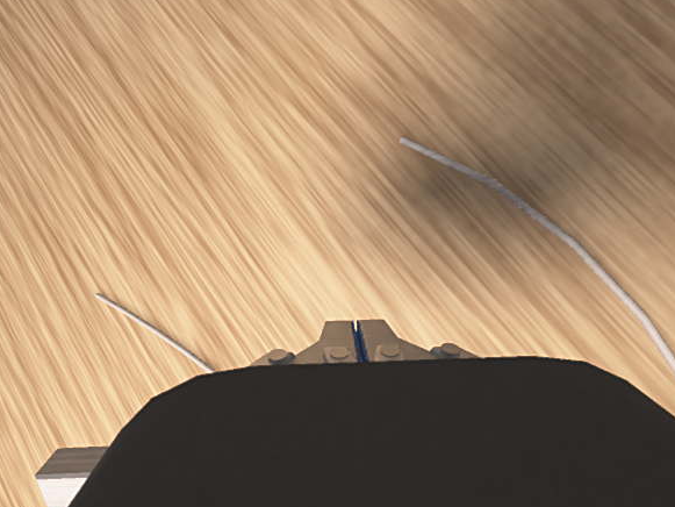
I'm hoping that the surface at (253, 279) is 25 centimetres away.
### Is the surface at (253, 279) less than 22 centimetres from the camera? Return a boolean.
true

